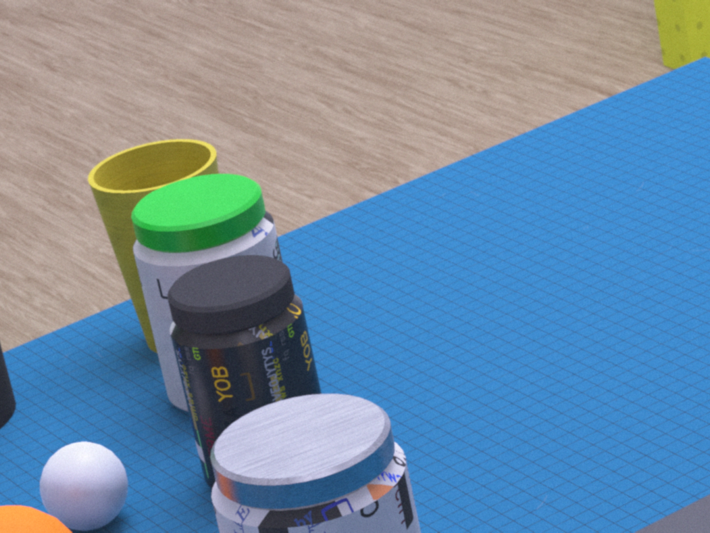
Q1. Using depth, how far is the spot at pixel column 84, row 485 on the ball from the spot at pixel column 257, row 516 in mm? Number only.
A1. 228

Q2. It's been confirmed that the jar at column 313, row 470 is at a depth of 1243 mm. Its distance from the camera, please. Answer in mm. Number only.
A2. 1243

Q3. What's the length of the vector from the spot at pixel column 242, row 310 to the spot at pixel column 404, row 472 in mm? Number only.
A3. 208

